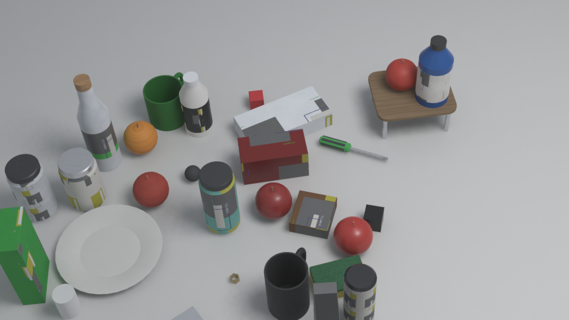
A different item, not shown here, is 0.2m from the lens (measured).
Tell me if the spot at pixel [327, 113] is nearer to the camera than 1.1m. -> no
